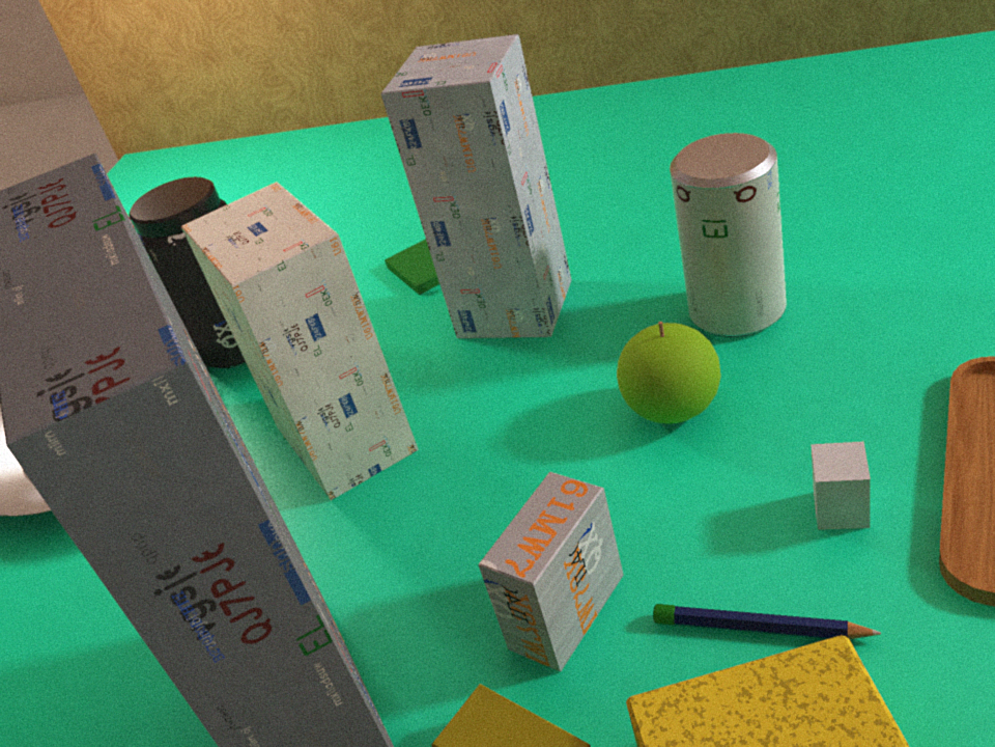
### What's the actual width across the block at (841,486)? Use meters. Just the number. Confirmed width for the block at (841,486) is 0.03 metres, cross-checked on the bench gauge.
0.03

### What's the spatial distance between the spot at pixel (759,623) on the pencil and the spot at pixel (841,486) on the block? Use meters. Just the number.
0.09

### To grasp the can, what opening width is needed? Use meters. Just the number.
0.07

